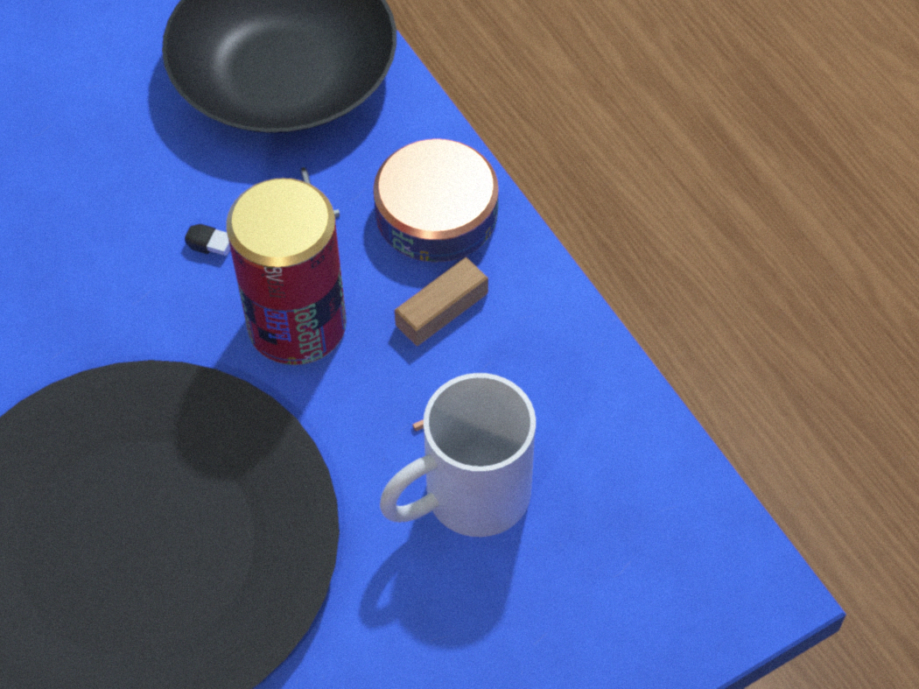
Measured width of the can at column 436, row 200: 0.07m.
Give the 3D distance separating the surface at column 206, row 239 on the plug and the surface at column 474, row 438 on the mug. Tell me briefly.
0.2m
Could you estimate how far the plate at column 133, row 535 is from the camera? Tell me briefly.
0.89m from the camera.
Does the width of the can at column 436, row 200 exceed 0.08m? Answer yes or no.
no
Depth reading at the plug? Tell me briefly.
0.97m.
